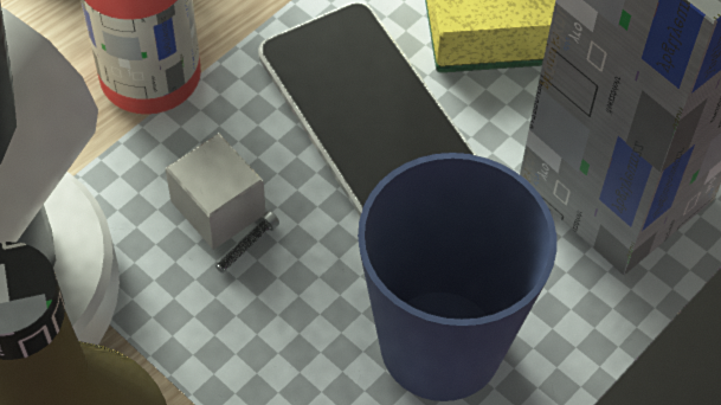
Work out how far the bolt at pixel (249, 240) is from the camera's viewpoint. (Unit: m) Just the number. 0.761
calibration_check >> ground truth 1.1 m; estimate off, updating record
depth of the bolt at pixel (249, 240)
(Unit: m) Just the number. 1.1
